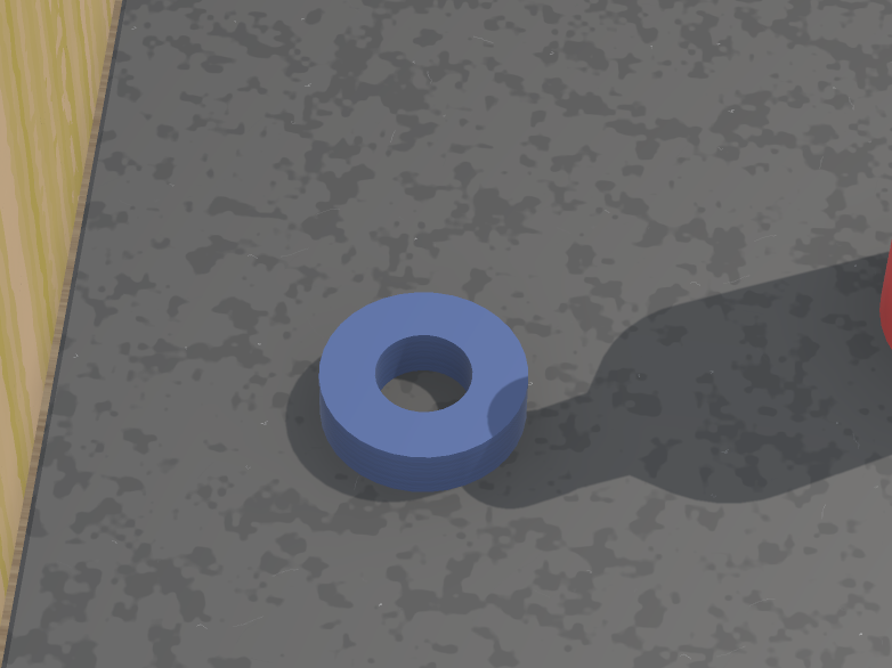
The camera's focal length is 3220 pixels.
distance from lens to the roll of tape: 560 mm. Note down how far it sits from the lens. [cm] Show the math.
Depth = 56.0 cm (your figure)
No estimate is needed, so the answer is 56.0 cm.
